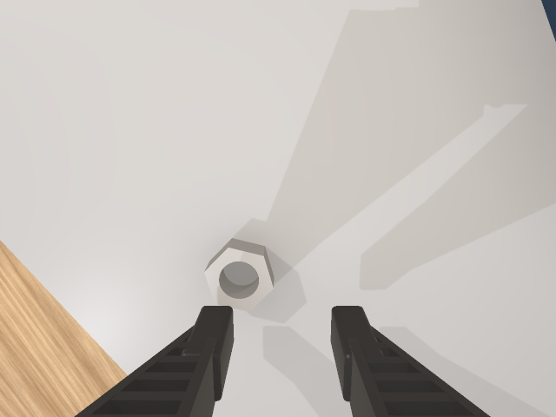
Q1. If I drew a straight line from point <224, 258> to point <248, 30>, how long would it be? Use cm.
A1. 6.8 centimeters

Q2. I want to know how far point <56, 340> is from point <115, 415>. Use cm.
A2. 8.4 centimeters

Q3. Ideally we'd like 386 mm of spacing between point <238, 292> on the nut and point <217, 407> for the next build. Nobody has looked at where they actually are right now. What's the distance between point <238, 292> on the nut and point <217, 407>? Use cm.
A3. 4.9 centimeters

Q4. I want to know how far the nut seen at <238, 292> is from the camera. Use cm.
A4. 12.3 centimeters

